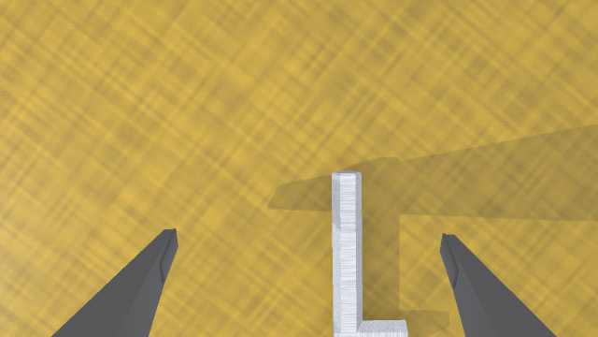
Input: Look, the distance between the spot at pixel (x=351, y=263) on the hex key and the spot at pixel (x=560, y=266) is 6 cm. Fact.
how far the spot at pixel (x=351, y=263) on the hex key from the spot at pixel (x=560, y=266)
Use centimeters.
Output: 6 cm
